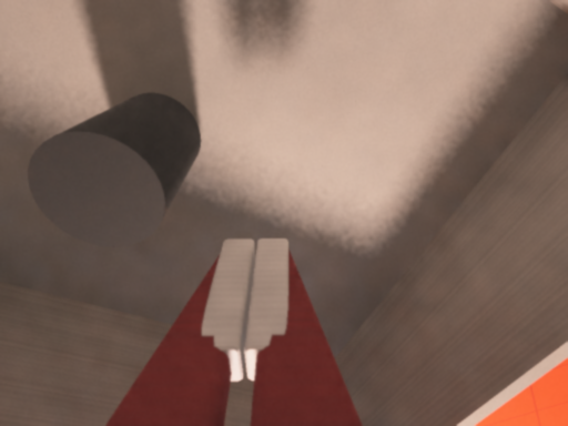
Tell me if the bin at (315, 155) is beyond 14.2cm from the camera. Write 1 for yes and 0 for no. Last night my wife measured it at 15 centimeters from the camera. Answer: 1.
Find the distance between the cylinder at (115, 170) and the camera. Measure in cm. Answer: 8.7cm.
